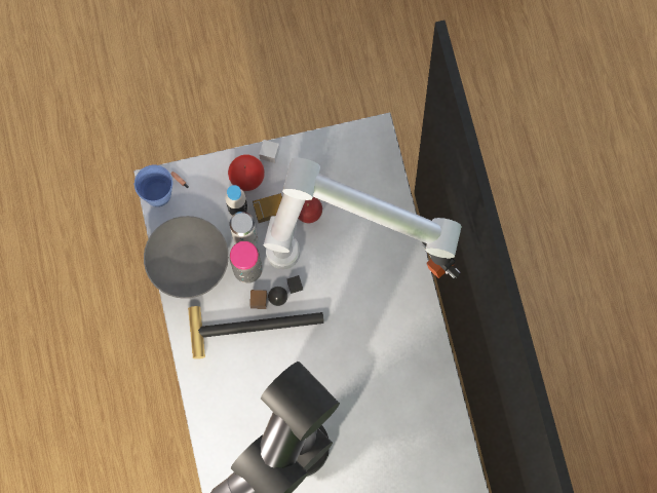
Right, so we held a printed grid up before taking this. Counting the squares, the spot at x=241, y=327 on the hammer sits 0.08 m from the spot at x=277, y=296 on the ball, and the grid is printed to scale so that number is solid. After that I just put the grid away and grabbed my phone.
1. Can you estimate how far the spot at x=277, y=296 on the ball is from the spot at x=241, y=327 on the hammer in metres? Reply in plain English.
The direct distance between the spot at x=241, y=327 on the hammer and the spot at x=277, y=296 on the ball works out to 0.08 m.
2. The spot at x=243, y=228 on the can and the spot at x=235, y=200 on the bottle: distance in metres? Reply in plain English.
The segment joining the spot at x=243, y=228 on the can and the spot at x=235, y=200 on the bottle has a length of 0.06 m.
